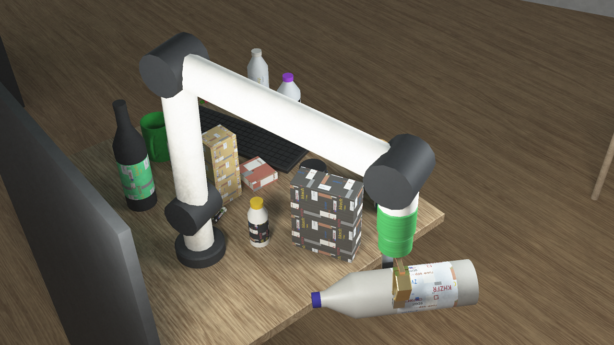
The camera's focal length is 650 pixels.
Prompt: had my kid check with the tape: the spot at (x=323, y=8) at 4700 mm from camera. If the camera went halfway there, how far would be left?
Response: 2350 mm

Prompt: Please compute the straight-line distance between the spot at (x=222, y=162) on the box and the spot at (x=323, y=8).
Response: about 3137 mm

